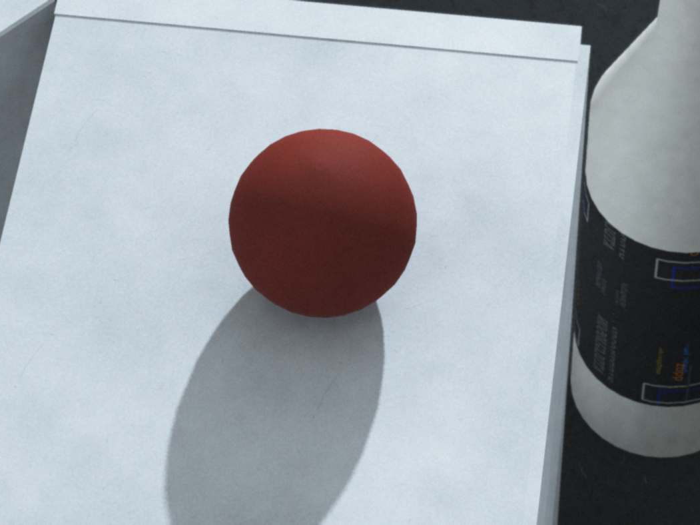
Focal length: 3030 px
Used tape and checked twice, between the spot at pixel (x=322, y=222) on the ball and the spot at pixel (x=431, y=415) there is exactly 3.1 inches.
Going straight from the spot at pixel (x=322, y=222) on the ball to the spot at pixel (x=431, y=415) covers 3.1 inches.
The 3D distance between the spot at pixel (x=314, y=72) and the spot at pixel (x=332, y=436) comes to 6.2 inches.
